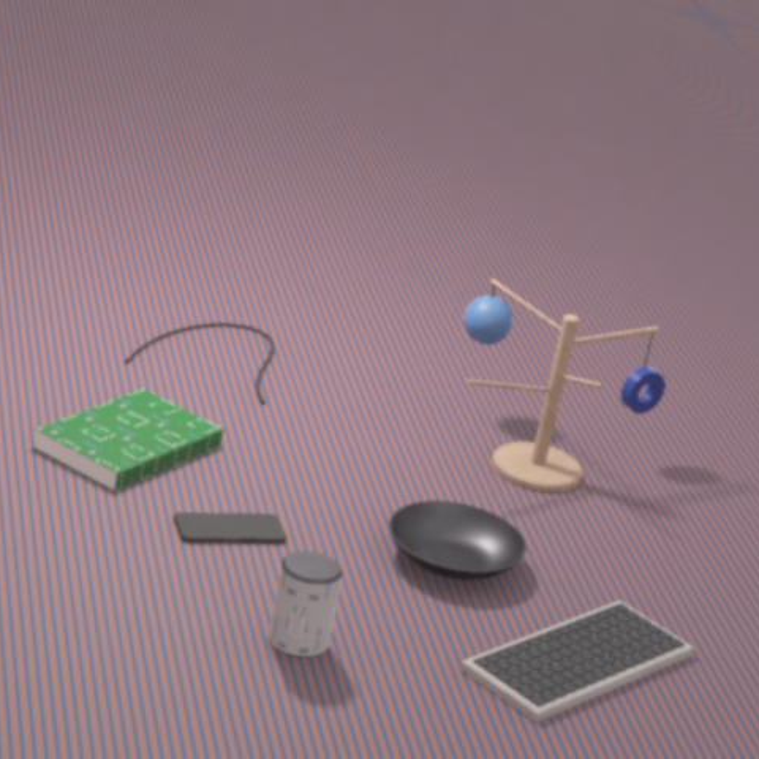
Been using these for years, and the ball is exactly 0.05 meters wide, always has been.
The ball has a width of 0.05 meters.
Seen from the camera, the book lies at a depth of 2.25 meters.
